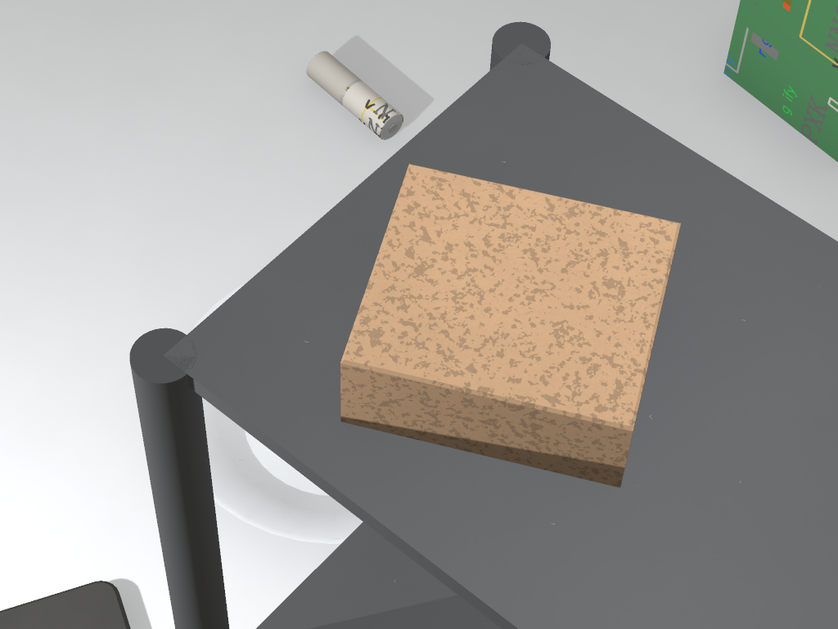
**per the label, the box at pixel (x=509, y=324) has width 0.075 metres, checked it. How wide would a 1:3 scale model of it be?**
0.025 metres

